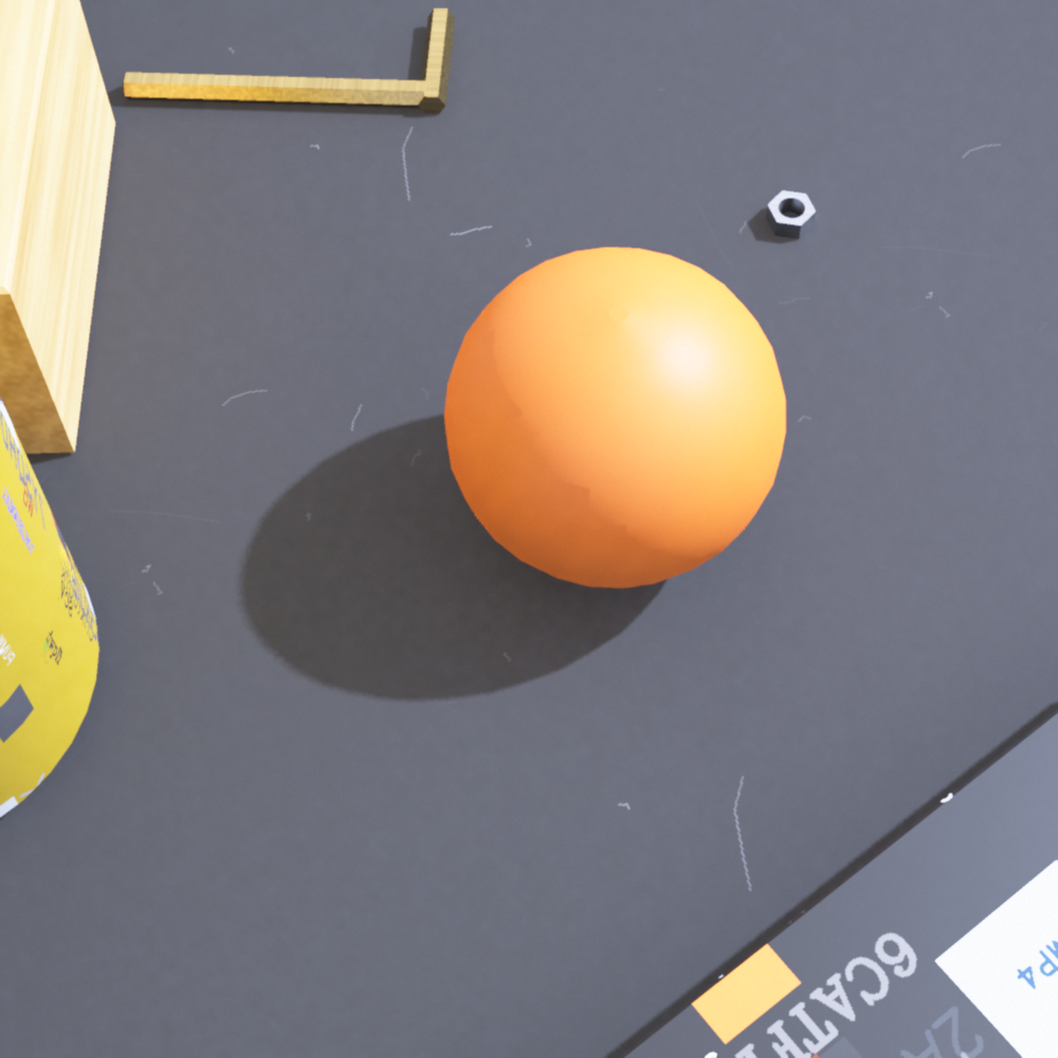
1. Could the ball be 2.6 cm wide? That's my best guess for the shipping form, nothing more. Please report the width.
6.5 cm
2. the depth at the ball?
33.4 cm
